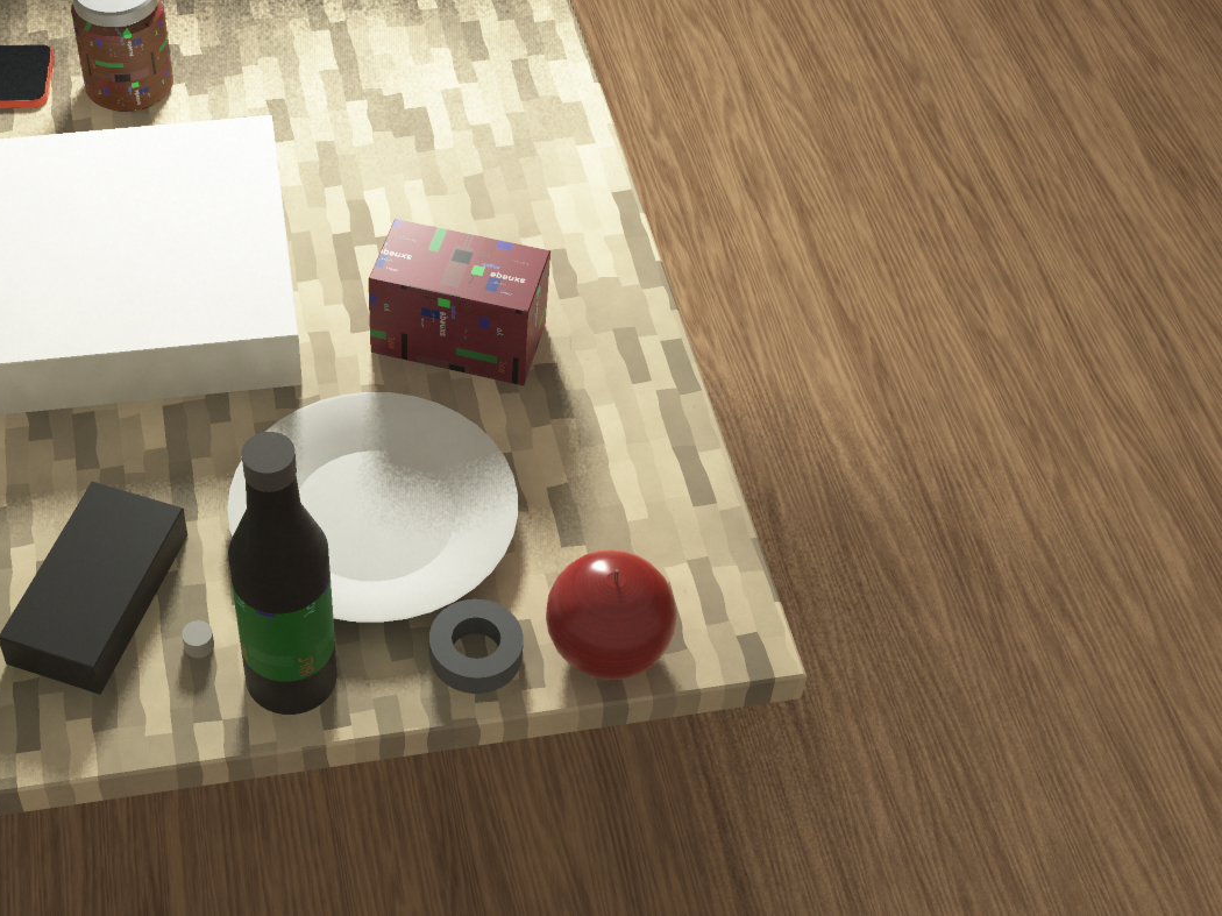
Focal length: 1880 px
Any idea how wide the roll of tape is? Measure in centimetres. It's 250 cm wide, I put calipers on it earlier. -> 250 cm can't be right. It looks like about 6 cm.
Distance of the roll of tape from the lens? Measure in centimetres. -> 121 cm, roughly.
